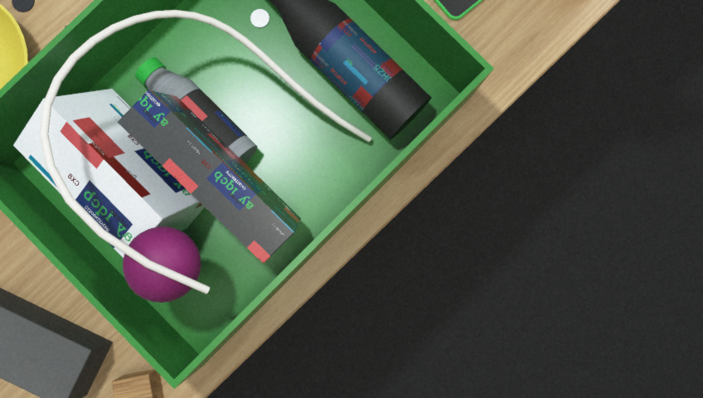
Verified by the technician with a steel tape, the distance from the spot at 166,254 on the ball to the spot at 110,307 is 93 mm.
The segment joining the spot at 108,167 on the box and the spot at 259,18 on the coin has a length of 257 mm.
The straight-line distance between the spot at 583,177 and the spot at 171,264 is 1077 mm.
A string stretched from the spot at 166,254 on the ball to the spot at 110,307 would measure 93 mm.
